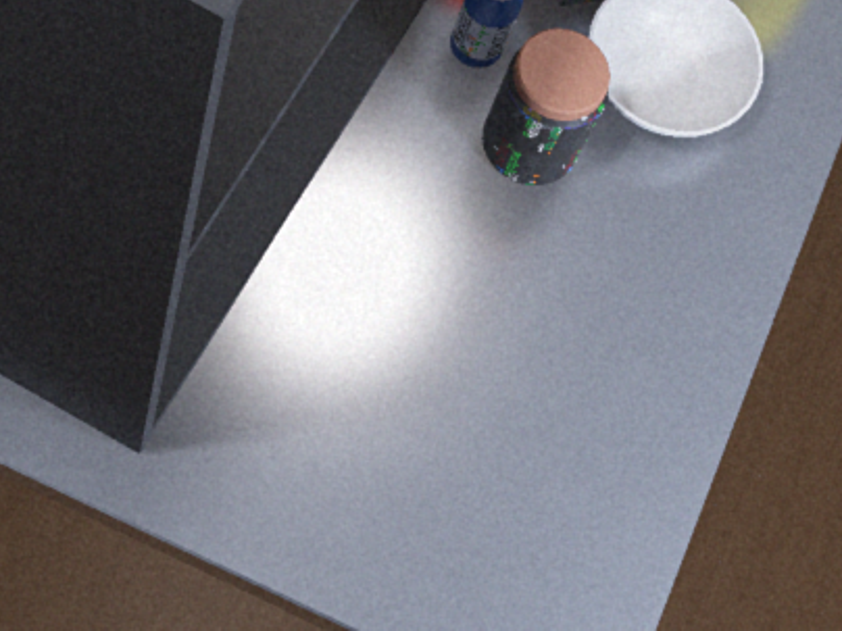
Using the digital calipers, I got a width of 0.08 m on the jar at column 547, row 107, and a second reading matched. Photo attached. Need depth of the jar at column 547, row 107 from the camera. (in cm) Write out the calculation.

Actual size ≈ 8.0 cm (your figure)
Opposite edges: (501, 84), (590, 129)
Size in the image = √((590 − 501)² + (129 − 84)²) = 100 px
Focal length ≈ 2330 px
Distance from the camera = focal length × actual size / size in the image = 2330 × 8.0 / 100 = 186.4 cm
